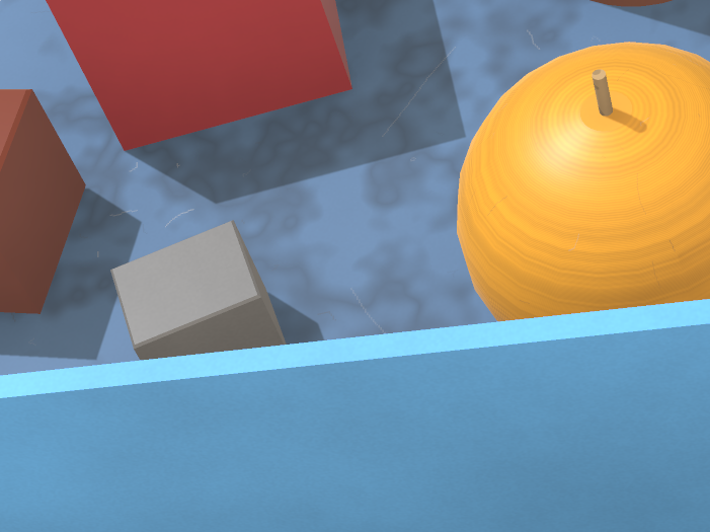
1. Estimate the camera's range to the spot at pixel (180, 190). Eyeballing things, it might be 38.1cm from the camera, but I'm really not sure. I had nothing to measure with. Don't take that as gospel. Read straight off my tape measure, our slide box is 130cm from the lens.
44.2cm
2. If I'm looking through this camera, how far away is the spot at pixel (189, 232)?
43.3cm
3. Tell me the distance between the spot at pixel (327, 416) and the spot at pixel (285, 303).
9.4cm
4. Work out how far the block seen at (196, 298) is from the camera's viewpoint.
38.7cm
